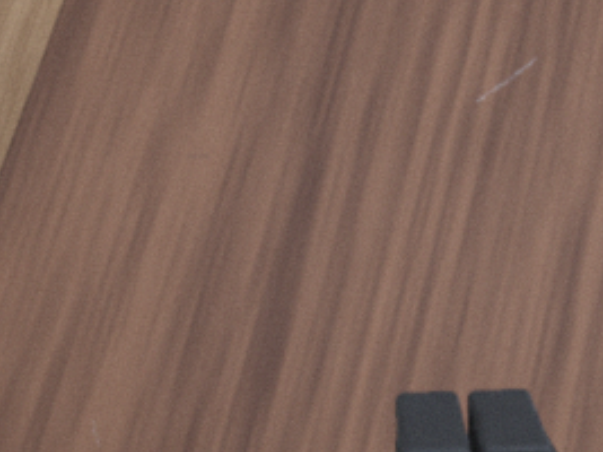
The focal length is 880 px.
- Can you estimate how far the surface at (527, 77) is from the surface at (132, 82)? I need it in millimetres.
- about 111 millimeters
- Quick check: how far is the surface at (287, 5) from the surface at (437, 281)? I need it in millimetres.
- about 90 millimeters
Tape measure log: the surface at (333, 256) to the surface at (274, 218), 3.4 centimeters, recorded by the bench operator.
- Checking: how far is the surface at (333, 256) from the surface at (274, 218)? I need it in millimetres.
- 34 millimeters
